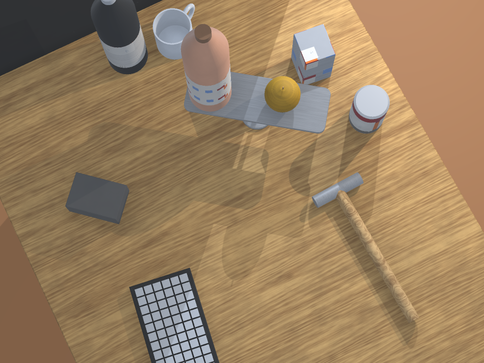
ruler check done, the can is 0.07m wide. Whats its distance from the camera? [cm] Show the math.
Real span ~ 7.0 cm (from the question)
Edges: (352, 102), (385, 116)
Span in pixels = sqrt((385 - 352)**2 + (116 - 102)**2) = 36 px
Focal length ~ 970 px
Distance from the camera = focal length * real span / span in pixels = 970 * 7.0 / 36 = 188.6 cm
